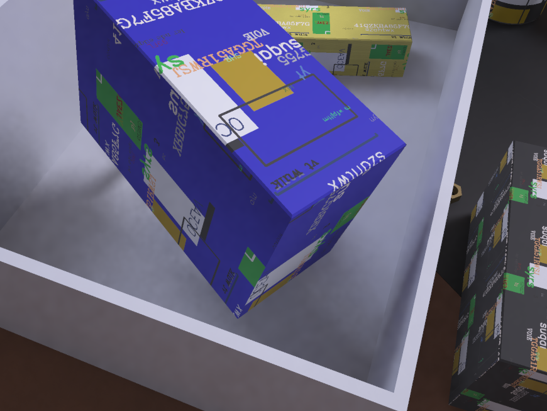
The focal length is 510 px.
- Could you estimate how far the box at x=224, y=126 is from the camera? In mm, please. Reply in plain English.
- Around 188 mm.
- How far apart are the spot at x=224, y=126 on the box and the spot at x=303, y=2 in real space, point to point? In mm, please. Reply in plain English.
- I get 341 mm.
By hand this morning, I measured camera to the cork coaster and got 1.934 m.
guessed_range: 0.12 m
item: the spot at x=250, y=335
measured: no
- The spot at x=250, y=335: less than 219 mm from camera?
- No.
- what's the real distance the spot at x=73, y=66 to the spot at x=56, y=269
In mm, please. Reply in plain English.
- 216 mm
